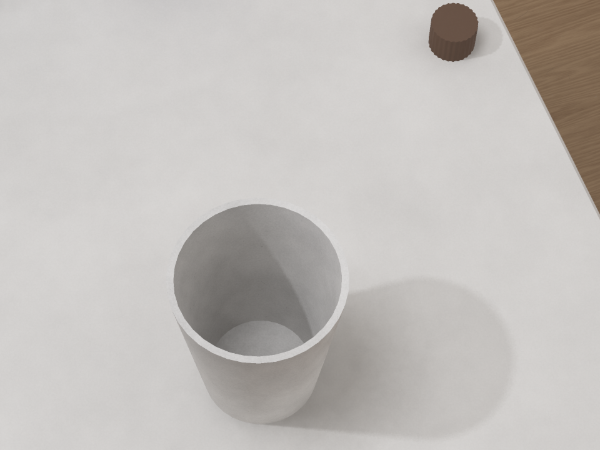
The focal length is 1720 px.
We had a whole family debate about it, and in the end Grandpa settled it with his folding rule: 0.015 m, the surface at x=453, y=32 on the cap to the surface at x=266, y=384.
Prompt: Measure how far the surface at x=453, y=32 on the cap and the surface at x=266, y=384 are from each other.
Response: It looks closer to 0.23 m, so I'd double-check that 0.015 m.

